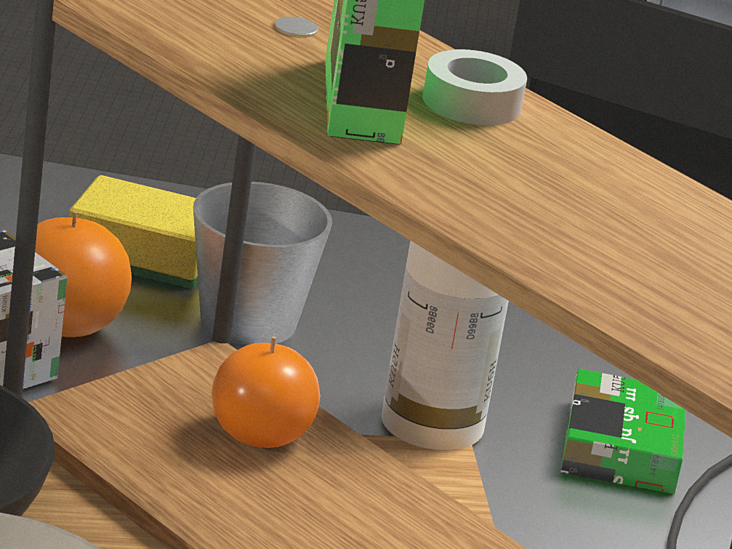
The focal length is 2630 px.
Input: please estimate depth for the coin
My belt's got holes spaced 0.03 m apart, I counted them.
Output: about 1.43 m
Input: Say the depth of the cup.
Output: about 1.65 m
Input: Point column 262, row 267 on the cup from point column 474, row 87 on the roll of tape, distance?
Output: about 0.33 m
